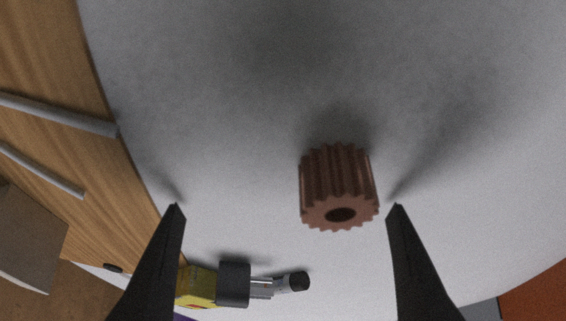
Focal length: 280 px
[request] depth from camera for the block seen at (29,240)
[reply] About 12 centimetres from the camera.
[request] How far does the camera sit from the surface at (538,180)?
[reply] Depth: 12 centimetres.
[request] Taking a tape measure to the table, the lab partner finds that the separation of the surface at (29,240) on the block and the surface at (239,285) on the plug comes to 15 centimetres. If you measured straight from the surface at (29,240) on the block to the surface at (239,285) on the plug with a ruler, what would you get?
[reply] Based on your figure, 15 centimetres.
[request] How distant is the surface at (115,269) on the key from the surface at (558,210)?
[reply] I get 43 centimetres.
